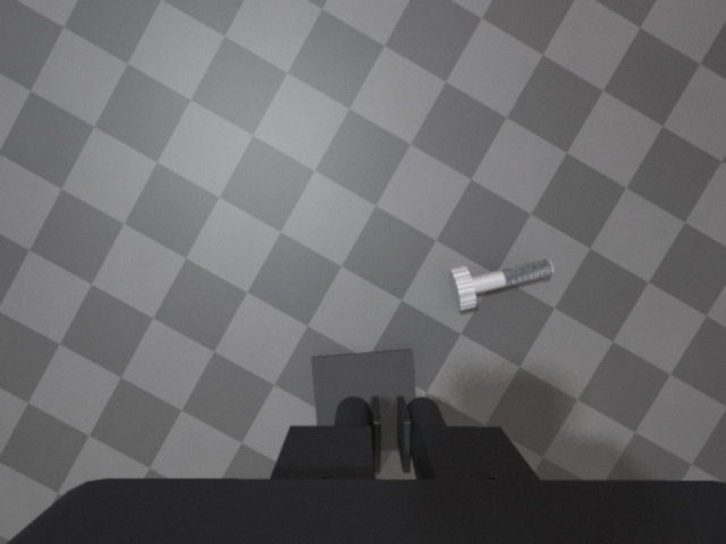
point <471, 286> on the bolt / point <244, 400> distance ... 11.8 cm
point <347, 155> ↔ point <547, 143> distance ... 9.2 cm
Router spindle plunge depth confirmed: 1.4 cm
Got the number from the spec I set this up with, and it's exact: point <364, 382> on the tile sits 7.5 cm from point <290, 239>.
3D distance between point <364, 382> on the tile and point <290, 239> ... 7.5 cm
